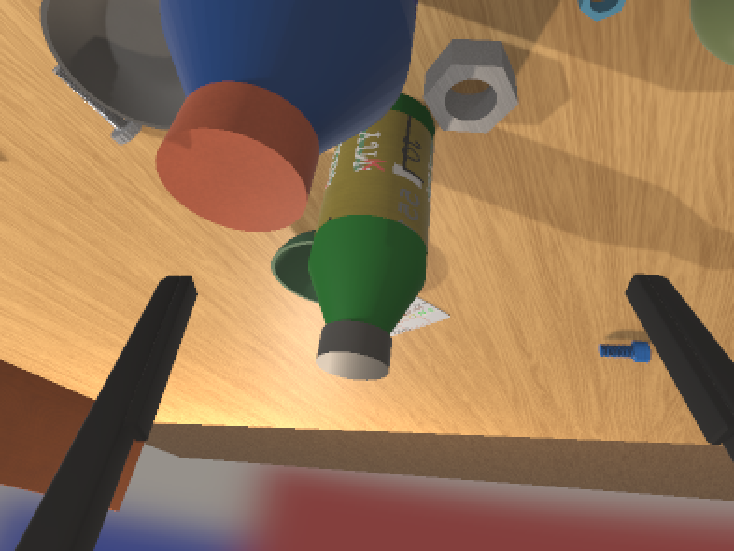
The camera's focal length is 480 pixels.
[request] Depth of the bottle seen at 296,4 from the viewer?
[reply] Roughly 89 mm
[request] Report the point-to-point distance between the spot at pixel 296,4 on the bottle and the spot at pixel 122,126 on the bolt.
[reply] Roughly 232 mm
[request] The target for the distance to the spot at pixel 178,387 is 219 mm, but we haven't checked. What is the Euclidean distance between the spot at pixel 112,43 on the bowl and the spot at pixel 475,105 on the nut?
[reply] Roughly 191 mm
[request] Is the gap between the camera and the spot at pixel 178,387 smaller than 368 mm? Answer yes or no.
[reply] No
